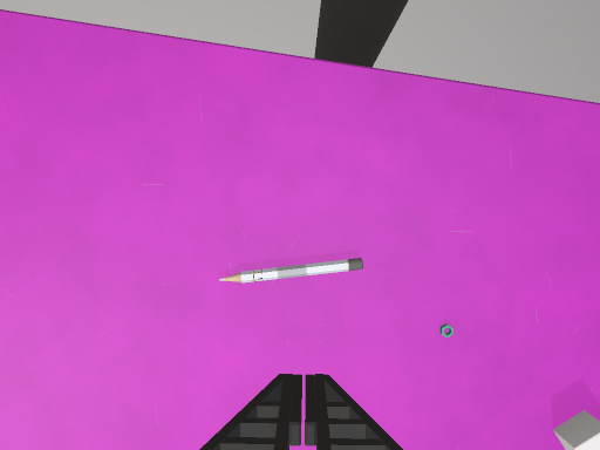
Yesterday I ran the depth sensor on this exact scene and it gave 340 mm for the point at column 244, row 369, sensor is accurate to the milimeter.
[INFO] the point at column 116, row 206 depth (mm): 335
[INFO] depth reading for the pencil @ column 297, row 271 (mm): 330
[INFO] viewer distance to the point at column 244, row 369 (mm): 340
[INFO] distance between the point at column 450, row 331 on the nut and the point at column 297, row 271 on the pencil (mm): 116
